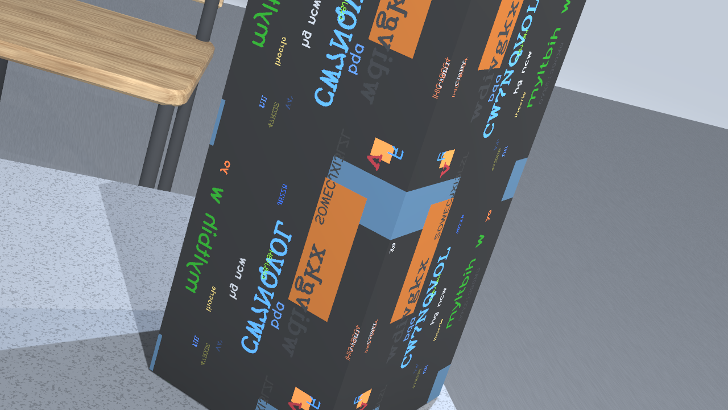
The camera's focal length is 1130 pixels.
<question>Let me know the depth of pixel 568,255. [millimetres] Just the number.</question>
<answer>3150</answer>
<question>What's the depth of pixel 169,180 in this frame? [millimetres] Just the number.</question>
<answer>2366</answer>
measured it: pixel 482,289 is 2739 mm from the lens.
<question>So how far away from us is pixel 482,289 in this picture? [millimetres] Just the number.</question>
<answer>2739</answer>
